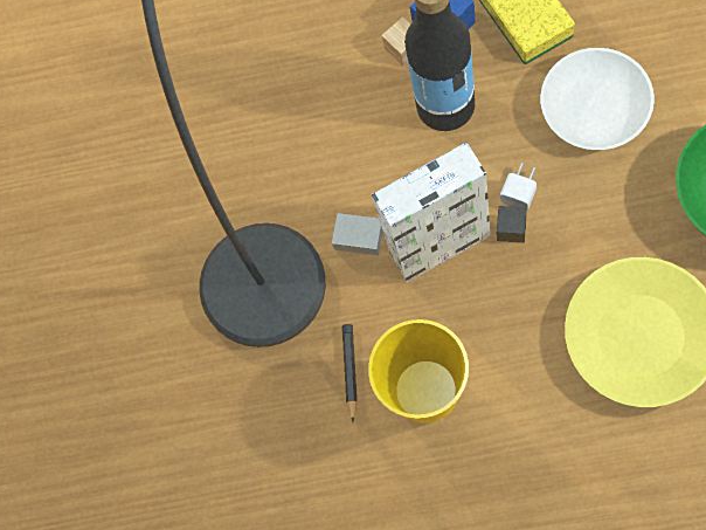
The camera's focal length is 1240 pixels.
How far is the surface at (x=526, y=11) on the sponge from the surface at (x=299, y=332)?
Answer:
396 mm.
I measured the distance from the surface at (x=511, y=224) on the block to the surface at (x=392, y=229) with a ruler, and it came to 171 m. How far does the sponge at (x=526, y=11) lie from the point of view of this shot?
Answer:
1242 mm.
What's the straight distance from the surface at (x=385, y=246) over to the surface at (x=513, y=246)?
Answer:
126 mm.
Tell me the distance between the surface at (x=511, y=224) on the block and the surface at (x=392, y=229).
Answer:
About 171 mm, going by the photo. Is 171 m a typo?
